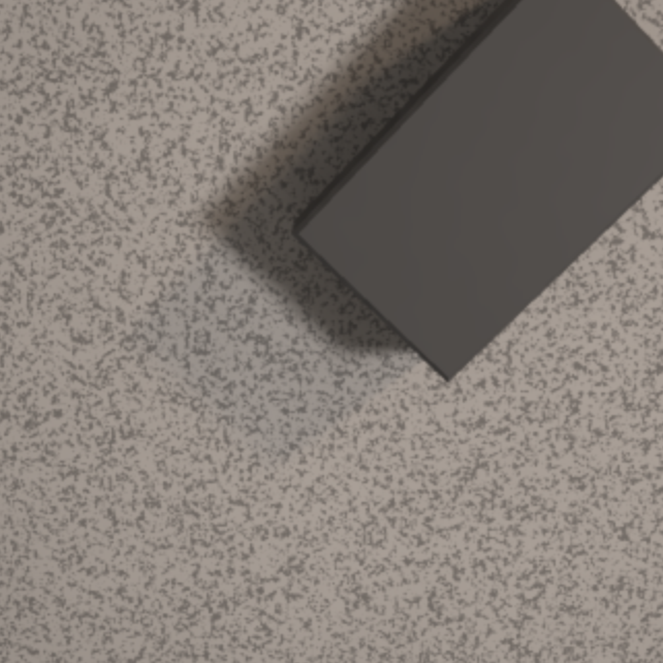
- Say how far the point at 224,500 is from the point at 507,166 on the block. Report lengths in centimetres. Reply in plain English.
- The 3D distance between the point at 507,166 on the block and the point at 224,500 comes to 12.9 cm.
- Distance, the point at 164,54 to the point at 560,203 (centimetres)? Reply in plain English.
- The 3D distance between the point at 164,54 and the point at 560,203 comes to 11.2 cm.
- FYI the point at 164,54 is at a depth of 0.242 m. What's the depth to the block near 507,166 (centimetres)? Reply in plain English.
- In camera coordinates, the block near 507,166 has a depth of 21.7 cm.
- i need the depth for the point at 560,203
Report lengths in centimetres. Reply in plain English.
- The point at 560,203 has a depth from the camera of 21.9 cm.
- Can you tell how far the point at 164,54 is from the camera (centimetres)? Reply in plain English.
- The range from the camera to the point at 164,54 is 24.2 cm.
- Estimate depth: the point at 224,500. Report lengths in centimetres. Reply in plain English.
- The point at 224,500 sits 26.9 cm from the camera.
